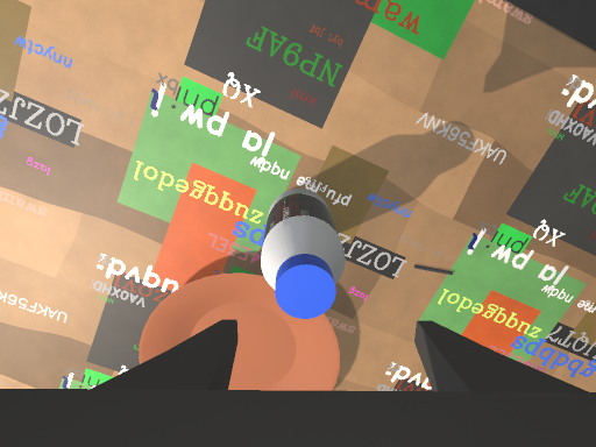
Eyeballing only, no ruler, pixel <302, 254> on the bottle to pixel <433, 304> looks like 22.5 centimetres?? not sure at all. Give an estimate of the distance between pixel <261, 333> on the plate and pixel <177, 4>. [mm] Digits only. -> 255
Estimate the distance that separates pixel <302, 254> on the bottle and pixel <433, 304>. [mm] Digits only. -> 182
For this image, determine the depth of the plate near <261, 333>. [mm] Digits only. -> 324
